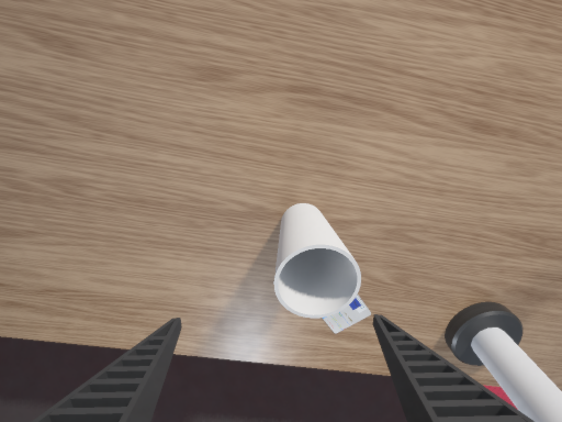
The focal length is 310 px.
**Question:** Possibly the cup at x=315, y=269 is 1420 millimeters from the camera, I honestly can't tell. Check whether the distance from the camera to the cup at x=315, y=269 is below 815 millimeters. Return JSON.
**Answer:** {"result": true}

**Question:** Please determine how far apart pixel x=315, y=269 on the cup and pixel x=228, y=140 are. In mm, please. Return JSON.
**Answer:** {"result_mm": 151}

